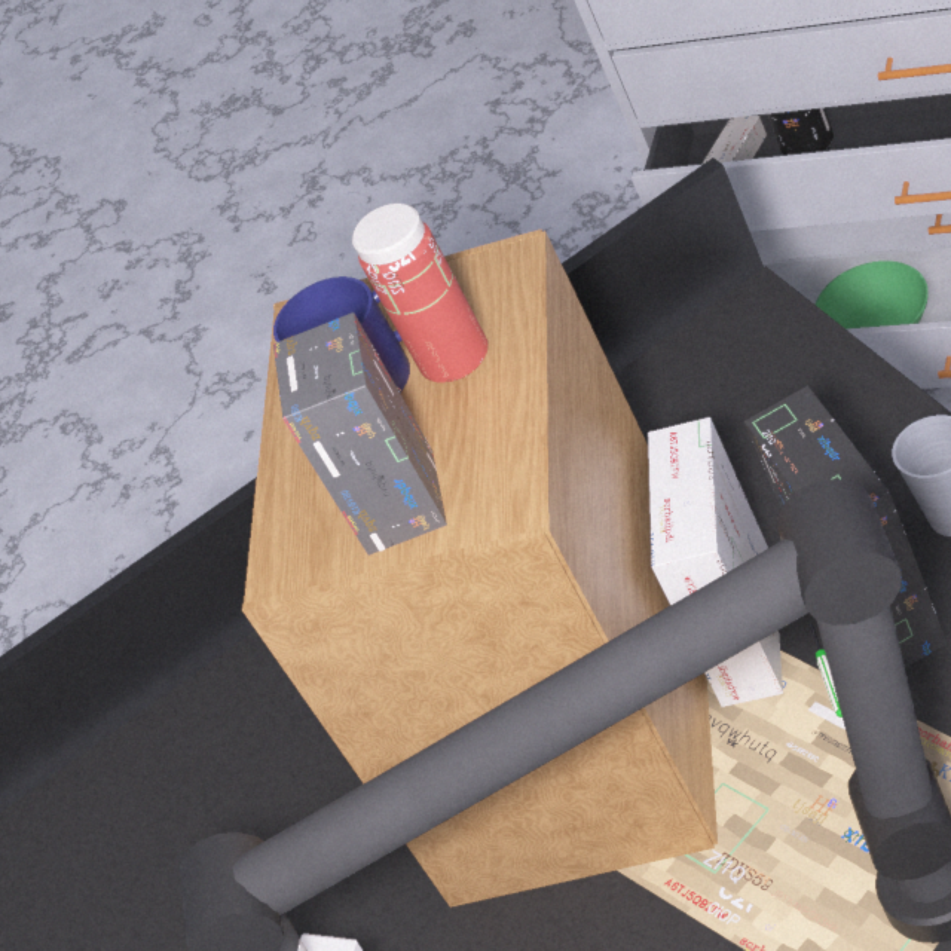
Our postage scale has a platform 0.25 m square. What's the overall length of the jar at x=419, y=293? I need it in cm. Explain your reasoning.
Distance from the camera ≈ 194.5 cm
Endpoints: (375, 209), (463, 377)
Span in pixels = √((463 − 375)² + (377 − 209)²) = 190 px
Focal length ≈ 2460 px
True span = distance from the camera × span in pixels / focal length = 194.5 × 190 / 2460 = 15.0 cm
